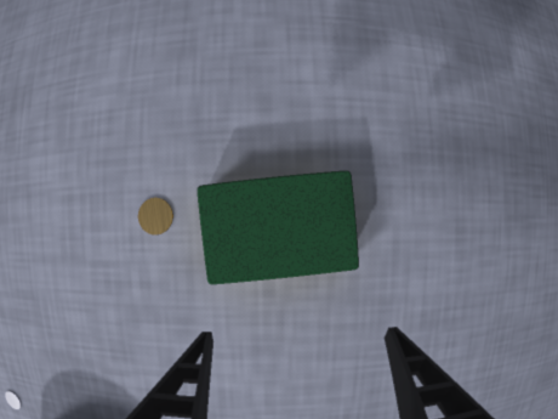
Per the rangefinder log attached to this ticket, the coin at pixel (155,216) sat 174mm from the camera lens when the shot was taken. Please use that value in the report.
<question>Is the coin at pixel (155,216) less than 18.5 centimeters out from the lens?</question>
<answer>yes</answer>
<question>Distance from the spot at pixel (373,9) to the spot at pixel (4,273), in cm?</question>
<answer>30.4 centimeters</answer>
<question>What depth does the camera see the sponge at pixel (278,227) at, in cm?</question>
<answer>15.3 centimeters</answer>
